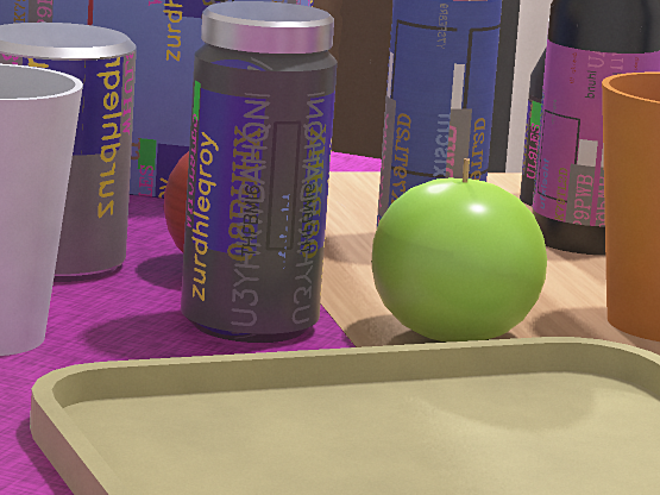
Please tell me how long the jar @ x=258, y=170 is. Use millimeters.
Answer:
145mm.
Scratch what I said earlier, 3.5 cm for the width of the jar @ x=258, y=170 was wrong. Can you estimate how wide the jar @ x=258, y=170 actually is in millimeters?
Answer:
60mm.
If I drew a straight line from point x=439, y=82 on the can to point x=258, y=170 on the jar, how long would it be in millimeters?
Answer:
181mm.
